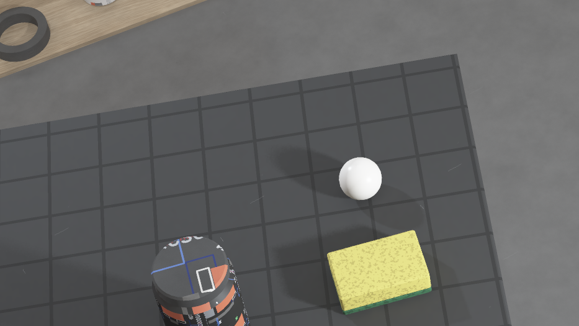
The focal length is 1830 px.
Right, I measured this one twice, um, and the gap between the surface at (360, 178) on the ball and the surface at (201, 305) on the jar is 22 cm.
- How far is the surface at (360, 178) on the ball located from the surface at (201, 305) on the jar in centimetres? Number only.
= 22
